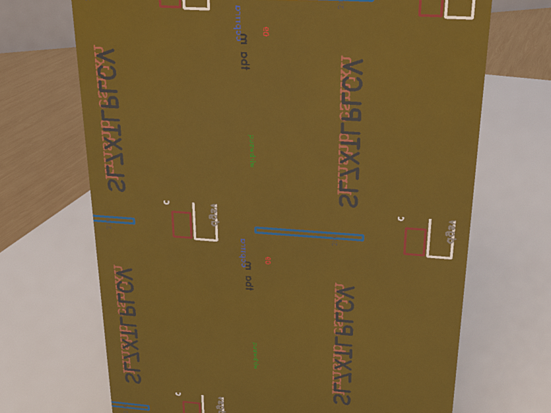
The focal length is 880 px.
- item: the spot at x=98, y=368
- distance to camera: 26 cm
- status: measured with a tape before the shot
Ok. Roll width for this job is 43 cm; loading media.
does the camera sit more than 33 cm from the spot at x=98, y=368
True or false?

false

